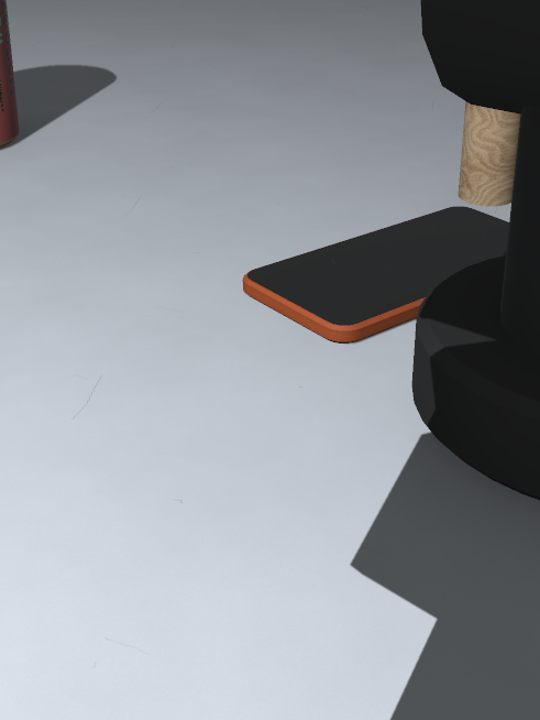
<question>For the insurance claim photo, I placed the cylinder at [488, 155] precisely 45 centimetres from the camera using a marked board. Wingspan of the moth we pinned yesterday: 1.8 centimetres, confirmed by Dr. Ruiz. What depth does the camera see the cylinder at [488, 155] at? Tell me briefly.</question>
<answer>Depth: 45 centimetres.</answer>
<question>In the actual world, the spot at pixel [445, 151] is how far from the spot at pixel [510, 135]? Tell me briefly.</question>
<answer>I get 8.6 centimetres.</answer>
